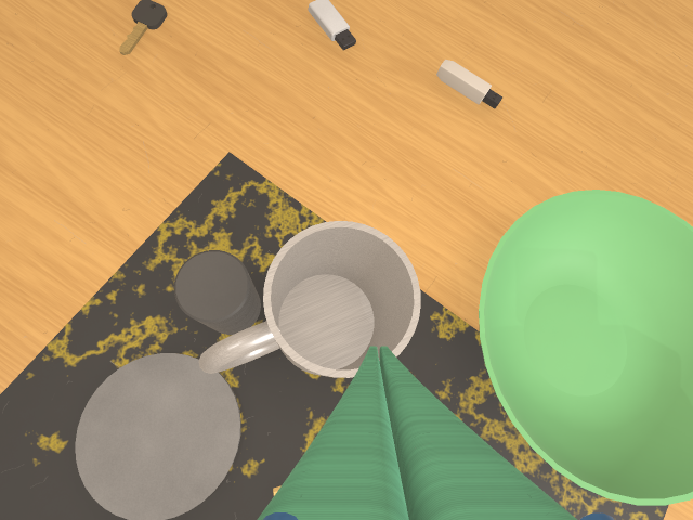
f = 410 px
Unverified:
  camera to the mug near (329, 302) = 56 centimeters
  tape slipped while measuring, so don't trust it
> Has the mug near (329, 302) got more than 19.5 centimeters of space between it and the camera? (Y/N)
Y
